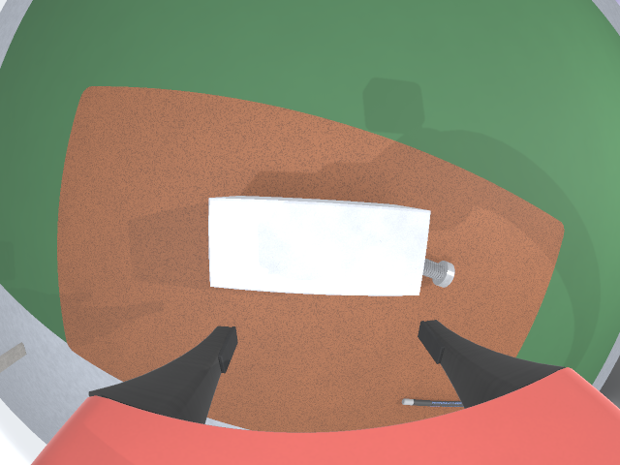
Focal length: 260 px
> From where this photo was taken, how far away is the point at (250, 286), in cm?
The point at (250, 286) sits about 15.9 centimeters away.
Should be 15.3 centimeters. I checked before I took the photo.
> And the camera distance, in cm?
Using the given value, 15.3 centimeters.
